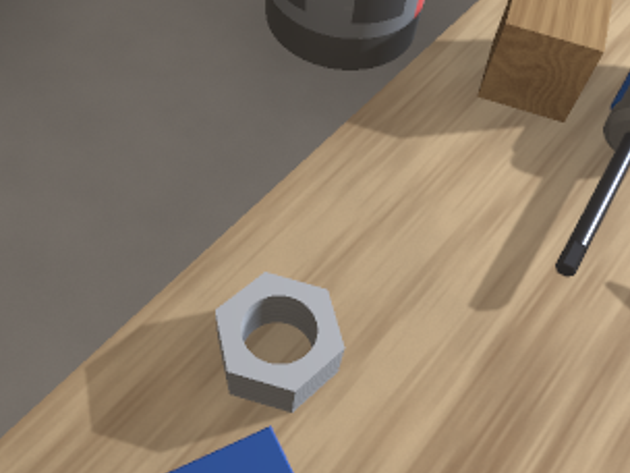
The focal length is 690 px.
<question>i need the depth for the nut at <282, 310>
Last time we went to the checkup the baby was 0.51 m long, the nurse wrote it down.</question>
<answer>Around 0.2 m</answer>
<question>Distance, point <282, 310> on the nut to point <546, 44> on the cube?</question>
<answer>Around 0.129 m</answer>
